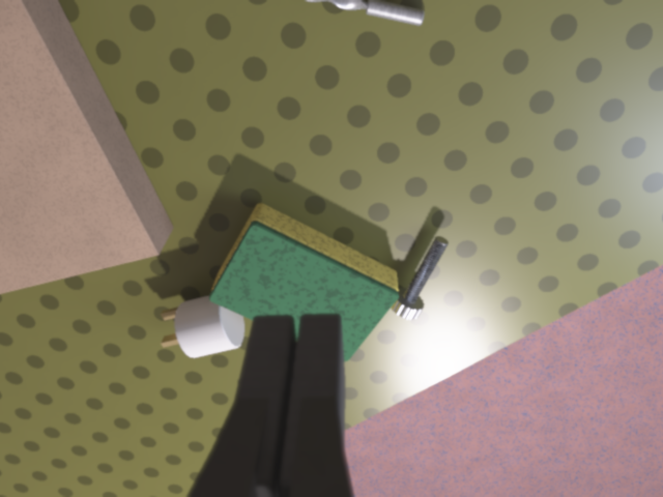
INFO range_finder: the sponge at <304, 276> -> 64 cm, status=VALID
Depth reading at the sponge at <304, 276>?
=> 64 cm
